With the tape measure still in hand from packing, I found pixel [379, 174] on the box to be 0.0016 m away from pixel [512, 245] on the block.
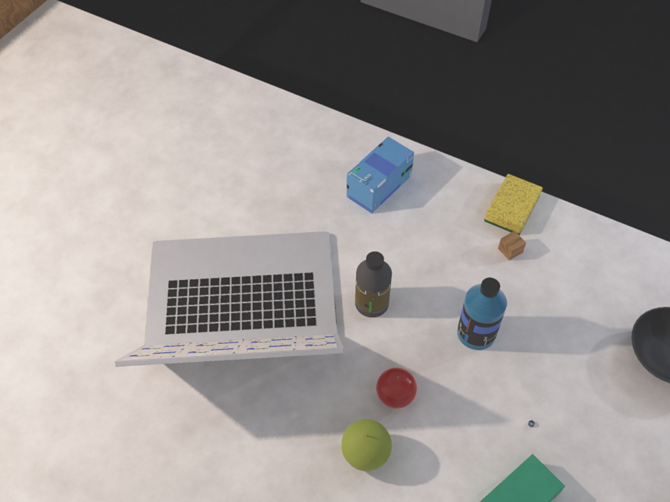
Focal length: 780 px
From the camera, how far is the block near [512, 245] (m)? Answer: About 1.44 m.
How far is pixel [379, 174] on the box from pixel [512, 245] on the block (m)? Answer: Roughly 0.28 m. The 0.0016 m figure must have the wrong number or unit.
